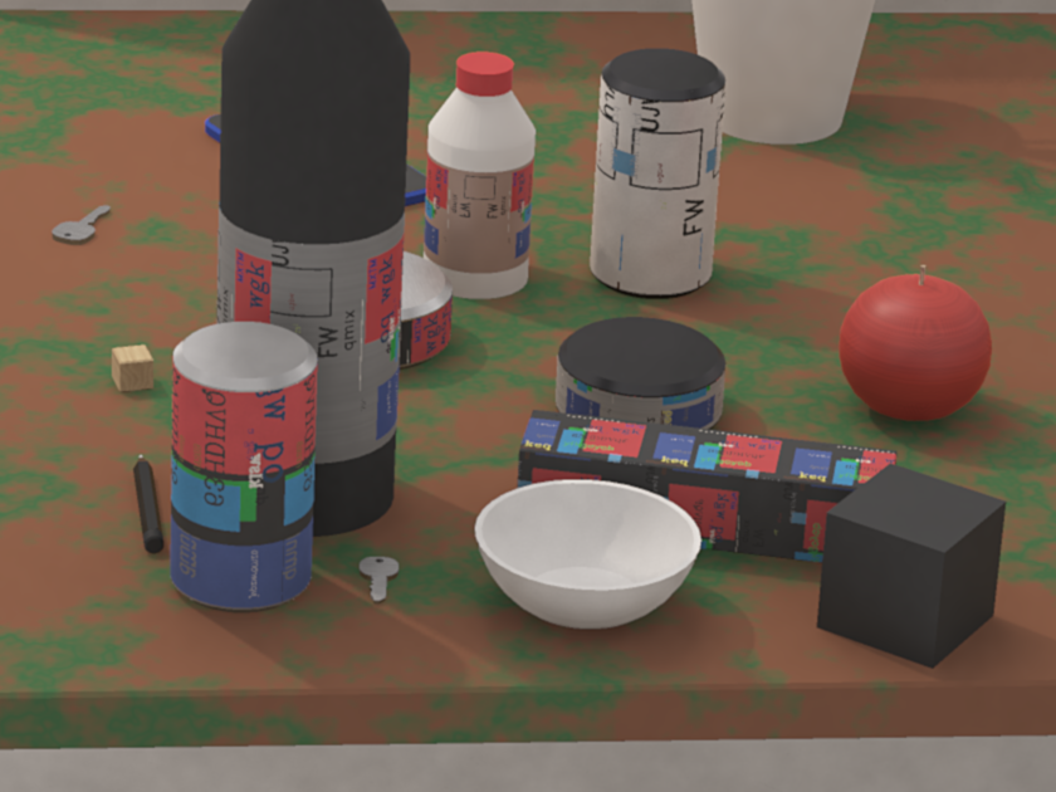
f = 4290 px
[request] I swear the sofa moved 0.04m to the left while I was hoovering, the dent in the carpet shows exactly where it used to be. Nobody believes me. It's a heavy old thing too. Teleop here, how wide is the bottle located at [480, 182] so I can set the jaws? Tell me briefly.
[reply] Roughly 0.06m.
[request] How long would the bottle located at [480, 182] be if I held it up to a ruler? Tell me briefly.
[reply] Maybe 0.13m.
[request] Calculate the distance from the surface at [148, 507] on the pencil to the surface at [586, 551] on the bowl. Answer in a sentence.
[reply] I'd say 0.21m.
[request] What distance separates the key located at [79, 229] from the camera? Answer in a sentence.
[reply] It's roughly 2.35m from the lens.
